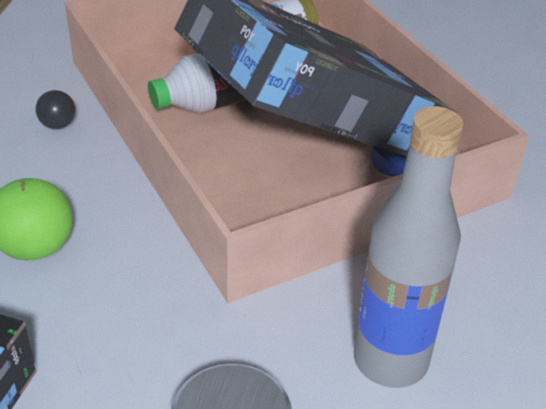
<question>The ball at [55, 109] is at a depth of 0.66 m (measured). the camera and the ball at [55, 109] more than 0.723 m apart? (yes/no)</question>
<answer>no</answer>
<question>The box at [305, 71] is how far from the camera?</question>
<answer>0.532 m</answer>
